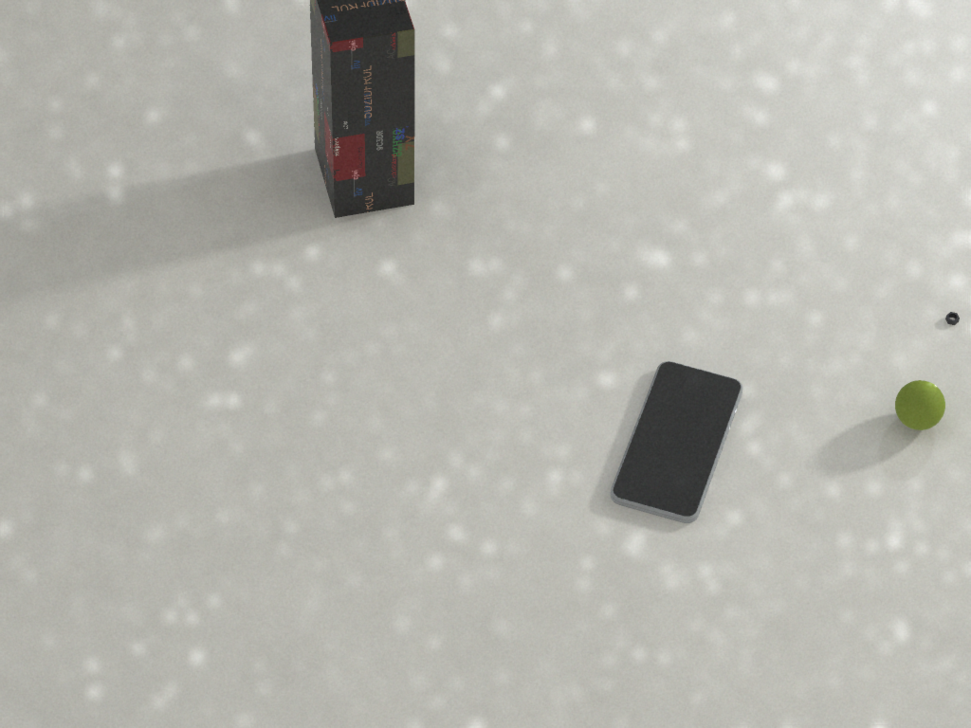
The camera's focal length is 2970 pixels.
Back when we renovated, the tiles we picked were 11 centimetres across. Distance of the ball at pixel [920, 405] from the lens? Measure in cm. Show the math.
Physical size ~ 3.9 cm
Edges: (895, 405), (944, 405)
Apparent size = 944 - 895 = 49 px
Depth = focal length * physical size / apparent size = 2970 * 3.9 / 49 = 236.4 cm
